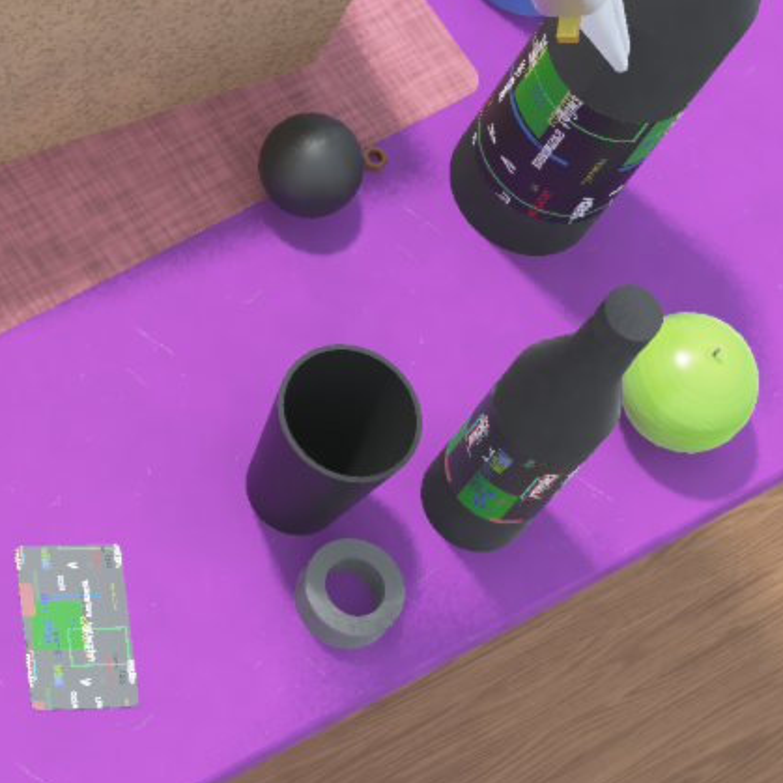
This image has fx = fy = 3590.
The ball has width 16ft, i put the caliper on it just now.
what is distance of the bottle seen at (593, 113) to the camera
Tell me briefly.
Close to 6.1ft.
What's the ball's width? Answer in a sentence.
It looks closer to 0.2ft, so I'd double-check that 16ft.
